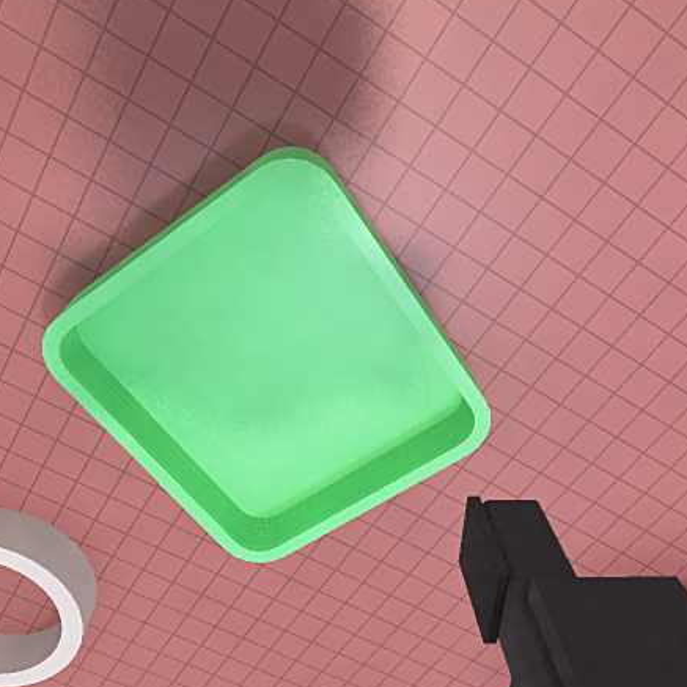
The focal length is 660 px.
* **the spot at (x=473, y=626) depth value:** 13.9 inches
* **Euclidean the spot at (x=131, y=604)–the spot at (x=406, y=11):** 11.9 inches
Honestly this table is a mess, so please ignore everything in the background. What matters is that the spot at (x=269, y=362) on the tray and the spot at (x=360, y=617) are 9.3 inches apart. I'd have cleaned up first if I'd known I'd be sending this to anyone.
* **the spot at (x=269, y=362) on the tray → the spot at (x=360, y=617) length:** 9.3 inches
